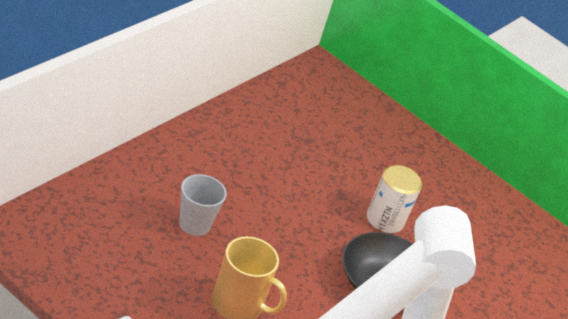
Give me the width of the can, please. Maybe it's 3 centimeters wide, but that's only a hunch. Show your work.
Distance from the camera ≈ 207.5 cm
Endpoints: (375, 191), (411, 207)
Span in the image = sqrt((411 - 375)^2 + (207 - 191)^2) = 39 px
Focal length ≈ 1150 px
Physical span = distance from the camera * span in the image / focal length = 207.5 * 39 / 1150 = 7.0 cm
